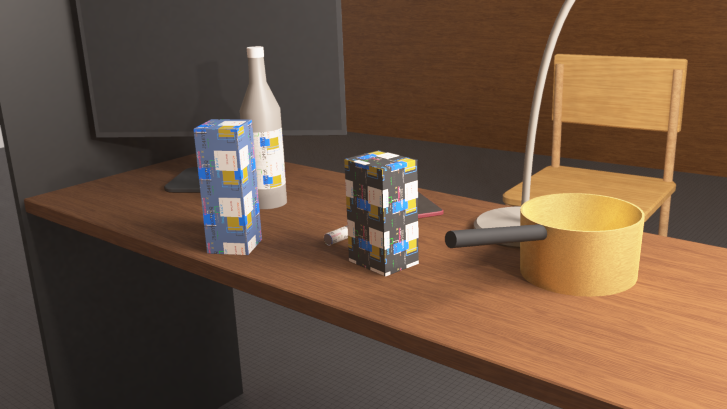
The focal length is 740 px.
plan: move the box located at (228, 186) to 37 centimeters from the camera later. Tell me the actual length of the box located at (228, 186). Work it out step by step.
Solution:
Depth ≈ 119.0 cm
Opposite edges: (222, 119), (233, 254)
Span in pixels = √((233 − 222)² + (254 − 119)²) = 135 px
Actual span = depth × span in pixels / focal length = 119.0 × 135 / 740 = 21.7 cm
